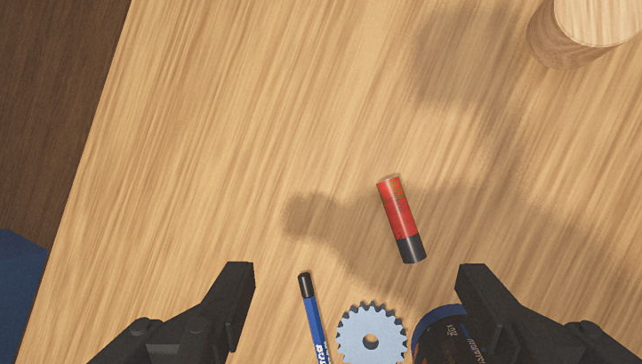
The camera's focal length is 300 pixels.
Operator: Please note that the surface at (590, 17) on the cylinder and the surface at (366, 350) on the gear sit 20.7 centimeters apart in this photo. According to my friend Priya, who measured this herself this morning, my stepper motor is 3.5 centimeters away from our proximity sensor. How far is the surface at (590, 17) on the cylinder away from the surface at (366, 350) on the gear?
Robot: 20.7 centimeters.
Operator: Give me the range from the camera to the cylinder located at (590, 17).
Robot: 13.6 centimeters.
